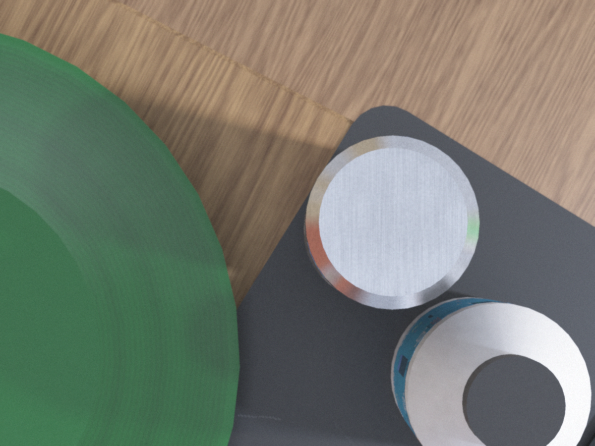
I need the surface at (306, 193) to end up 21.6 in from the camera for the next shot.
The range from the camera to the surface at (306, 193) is 24.5 in.
